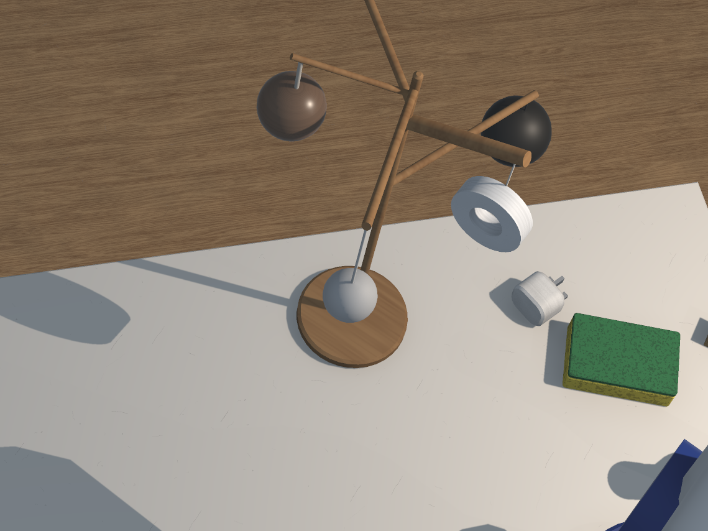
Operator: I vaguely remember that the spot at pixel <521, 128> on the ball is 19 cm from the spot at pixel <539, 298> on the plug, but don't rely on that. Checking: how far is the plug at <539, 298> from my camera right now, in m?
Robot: roughly 1.71 m
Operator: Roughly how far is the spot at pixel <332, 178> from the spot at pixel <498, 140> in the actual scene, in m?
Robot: roughly 1.29 m
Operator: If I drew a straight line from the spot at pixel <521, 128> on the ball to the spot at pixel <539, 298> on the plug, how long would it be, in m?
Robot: roughly 0.21 m
